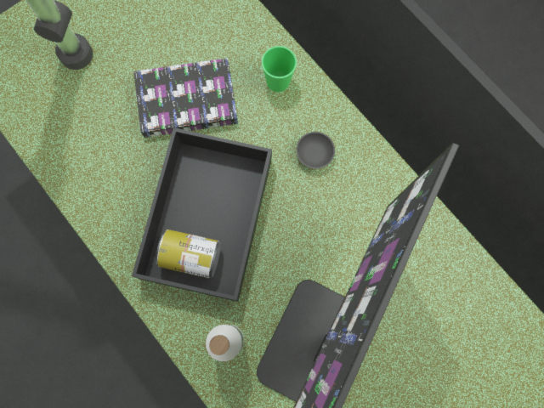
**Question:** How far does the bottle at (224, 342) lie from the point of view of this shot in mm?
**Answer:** It's 808 millimeters away.

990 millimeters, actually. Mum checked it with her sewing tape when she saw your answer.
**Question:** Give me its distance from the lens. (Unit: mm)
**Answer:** 990 millimeters, as you mentioned.

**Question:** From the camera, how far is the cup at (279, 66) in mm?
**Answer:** Depth: 1395 millimeters.

